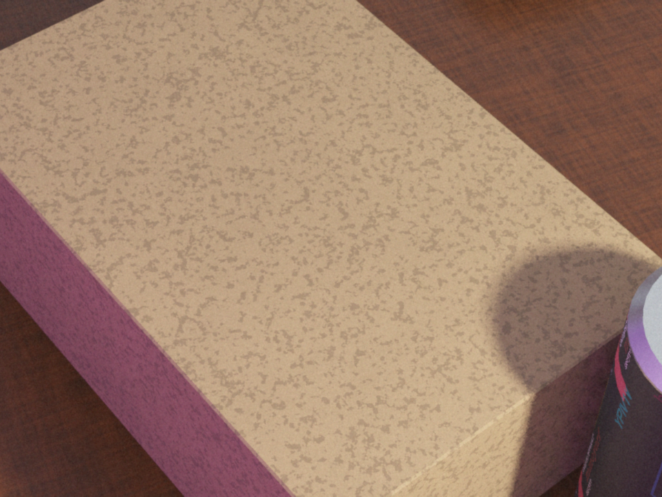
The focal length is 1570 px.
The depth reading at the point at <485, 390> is 0.505 meters.
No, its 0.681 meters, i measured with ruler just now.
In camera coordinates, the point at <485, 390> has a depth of 0.681 meters.
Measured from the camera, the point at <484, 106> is 0.949 meters away.
